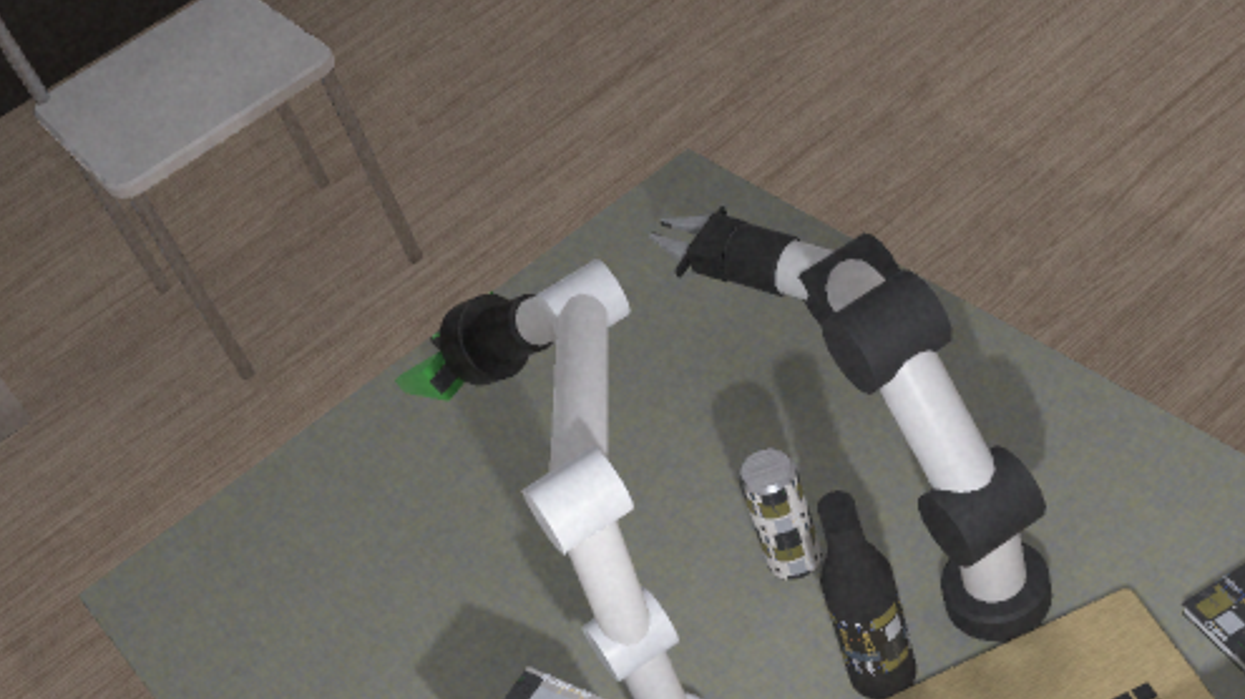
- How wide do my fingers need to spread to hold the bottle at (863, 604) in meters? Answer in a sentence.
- The width across the bottle at (863, 604) works out to 0.05 metres.
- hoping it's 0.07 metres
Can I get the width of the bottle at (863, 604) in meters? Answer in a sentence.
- For the bottle at (863, 604), the width is 0.05 metres.
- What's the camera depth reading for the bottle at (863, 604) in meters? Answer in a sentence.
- The range from the camera to the bottle at (863, 604) is 1.34 metres.
